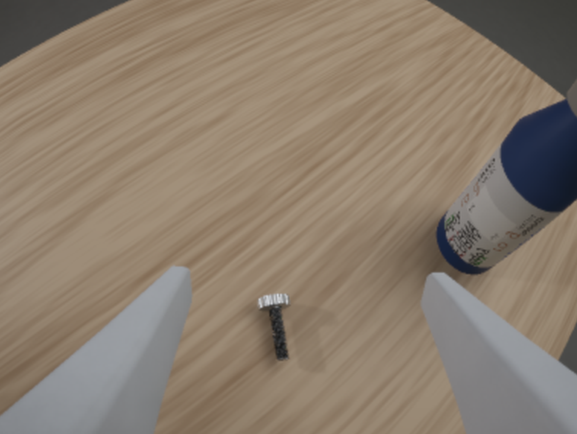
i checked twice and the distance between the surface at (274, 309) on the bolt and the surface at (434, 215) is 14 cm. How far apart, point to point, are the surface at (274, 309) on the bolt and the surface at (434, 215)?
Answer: It comes to 14 cm.
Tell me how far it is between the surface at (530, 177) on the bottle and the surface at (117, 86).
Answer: 32.9 cm
